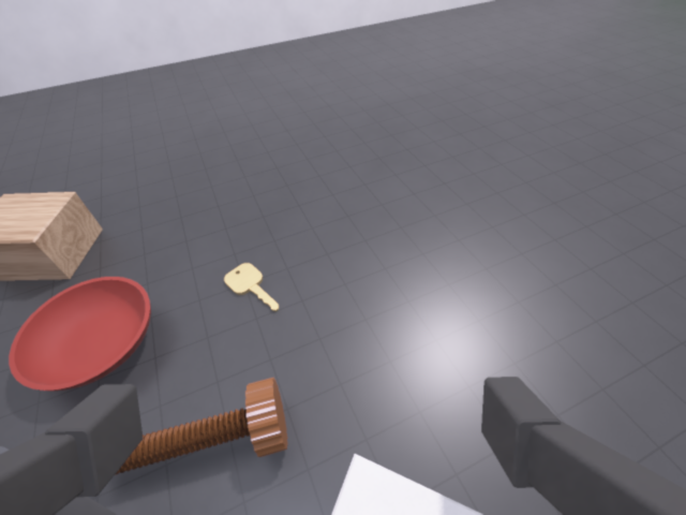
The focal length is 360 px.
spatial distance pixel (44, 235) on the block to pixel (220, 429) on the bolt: 0.214m
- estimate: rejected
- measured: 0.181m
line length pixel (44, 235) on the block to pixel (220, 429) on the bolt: 0.181m
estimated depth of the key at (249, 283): 0.241m
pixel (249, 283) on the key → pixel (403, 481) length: 0.167m
